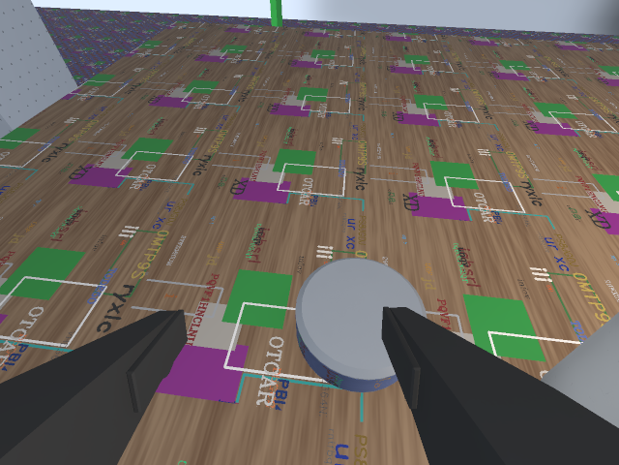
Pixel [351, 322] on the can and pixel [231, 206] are 17.7 cm apart.
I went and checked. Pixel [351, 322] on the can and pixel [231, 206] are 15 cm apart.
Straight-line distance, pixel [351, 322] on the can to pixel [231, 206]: 15 cm.
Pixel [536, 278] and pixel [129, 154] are 37.3 cm apart.
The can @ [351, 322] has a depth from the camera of 15.8 cm.
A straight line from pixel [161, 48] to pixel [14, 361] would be 52.4 cm long.
